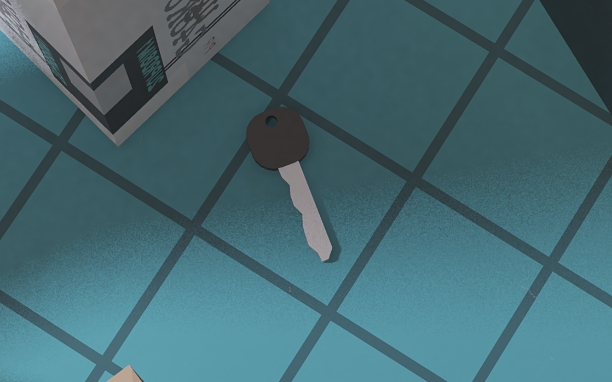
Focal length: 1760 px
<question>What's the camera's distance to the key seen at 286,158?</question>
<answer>57.2cm</answer>
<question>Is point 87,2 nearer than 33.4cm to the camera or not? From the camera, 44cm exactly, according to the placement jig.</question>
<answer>No</answer>
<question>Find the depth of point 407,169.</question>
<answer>57cm</answer>
